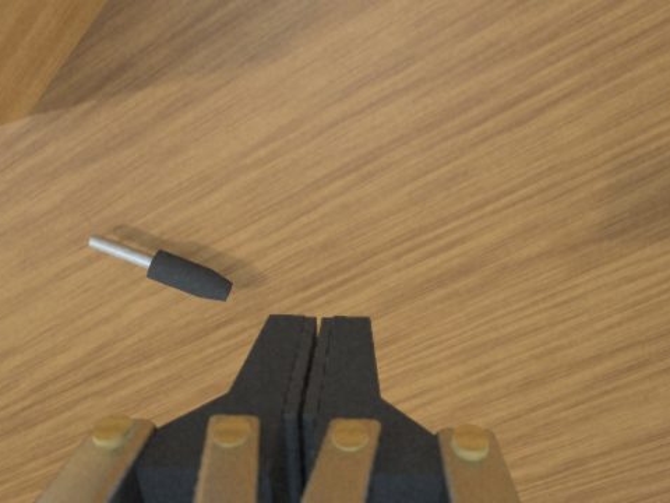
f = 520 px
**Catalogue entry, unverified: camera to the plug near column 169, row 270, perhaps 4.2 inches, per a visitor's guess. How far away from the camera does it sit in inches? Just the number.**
5.7

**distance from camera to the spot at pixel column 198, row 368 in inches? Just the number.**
6.7

